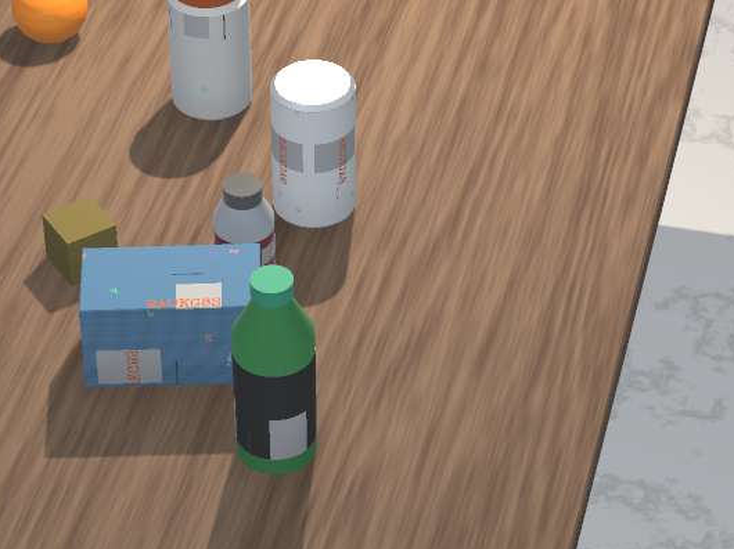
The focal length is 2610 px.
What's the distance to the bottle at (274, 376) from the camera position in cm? About 180 cm.
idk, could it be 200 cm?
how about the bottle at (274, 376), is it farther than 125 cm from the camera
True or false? True.
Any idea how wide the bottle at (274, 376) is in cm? About 6 cm.
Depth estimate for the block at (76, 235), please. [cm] About 201 cm.
